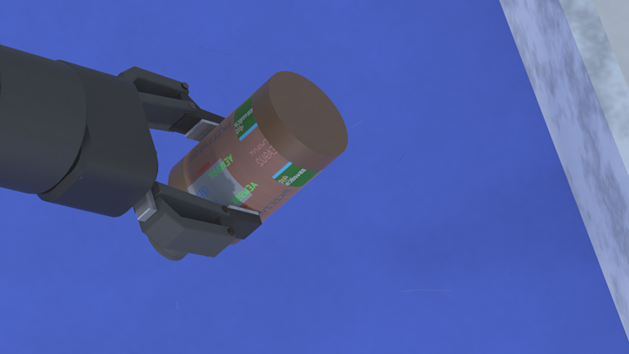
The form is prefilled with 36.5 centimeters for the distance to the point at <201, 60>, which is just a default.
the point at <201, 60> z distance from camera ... 144.8 centimeters
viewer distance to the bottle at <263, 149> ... 119.8 centimeters
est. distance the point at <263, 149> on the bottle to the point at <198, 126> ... 6.3 centimeters
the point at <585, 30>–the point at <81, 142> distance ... 35 centimeters
